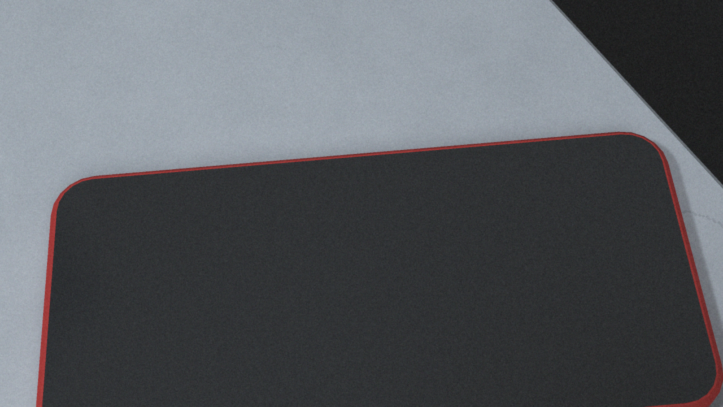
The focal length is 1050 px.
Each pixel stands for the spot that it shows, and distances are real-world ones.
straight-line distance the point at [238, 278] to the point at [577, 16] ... 82 centimeters
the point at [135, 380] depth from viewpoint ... 24.5 centimeters
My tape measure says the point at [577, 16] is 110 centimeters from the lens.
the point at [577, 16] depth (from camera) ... 110 centimeters
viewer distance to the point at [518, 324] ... 27 centimeters
